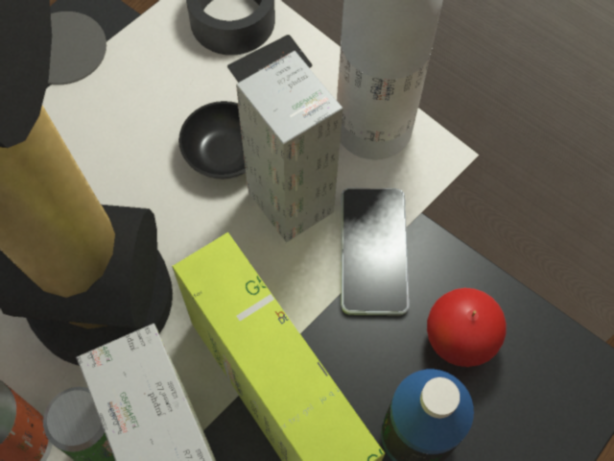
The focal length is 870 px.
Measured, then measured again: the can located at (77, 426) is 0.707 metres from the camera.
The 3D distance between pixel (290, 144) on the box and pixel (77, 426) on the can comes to 0.291 metres.
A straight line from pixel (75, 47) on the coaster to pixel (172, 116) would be 0.149 metres long.
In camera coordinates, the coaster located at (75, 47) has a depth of 1.019 metres.
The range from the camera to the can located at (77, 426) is 0.707 metres.
